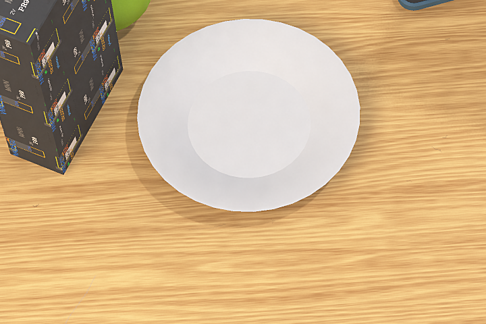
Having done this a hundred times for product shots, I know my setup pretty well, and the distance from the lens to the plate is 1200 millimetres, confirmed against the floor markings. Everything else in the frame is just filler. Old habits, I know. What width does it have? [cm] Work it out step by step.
Depth = 120.0 cm (from the question)
Edges: (138, 115), (359, 115)
Size in pixels = 359 - 138 = 221 px
Focal length ≈ 1730 px
Physical size = depth × size in pixels / focal length = 120.0 × 221 / 1730 = 15.3 cm
